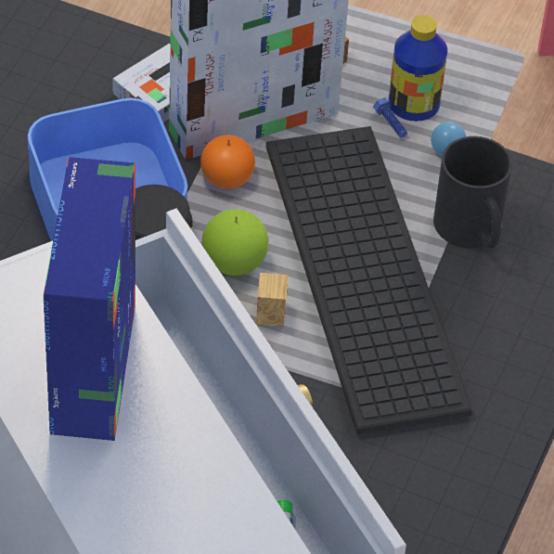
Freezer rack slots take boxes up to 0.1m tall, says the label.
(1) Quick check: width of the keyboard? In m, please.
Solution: 0.13
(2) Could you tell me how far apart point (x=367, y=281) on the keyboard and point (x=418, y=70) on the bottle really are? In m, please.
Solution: 0.28
